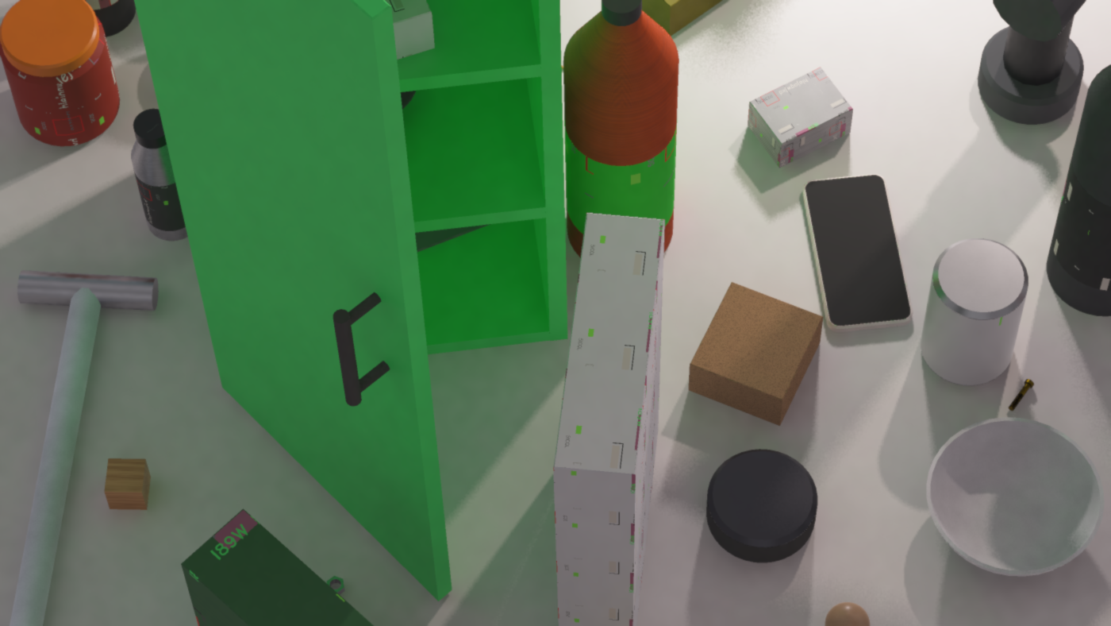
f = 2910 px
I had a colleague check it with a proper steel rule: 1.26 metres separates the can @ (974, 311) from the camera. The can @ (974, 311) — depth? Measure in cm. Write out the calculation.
Distance ≈ 126.0 cm (as stated)
So the depth is 126.0 cm.
